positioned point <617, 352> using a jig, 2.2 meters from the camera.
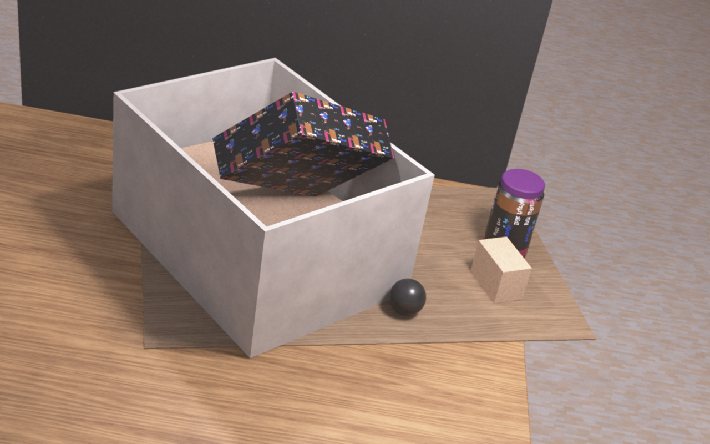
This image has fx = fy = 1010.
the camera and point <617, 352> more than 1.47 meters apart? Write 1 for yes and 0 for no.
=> 1
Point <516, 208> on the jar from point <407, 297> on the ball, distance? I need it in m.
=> Straight line: 0.21 meters.
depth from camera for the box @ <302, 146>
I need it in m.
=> That's 1.15 meters.
